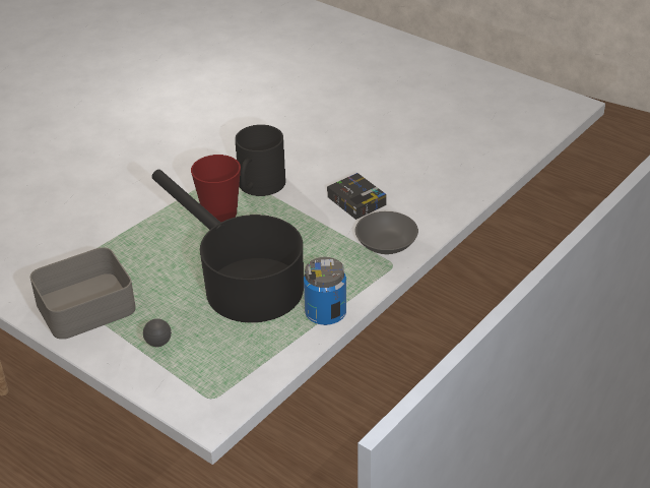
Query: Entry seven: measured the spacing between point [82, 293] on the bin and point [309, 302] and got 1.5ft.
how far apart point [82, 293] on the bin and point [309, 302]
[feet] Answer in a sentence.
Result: I get 1.5ft.
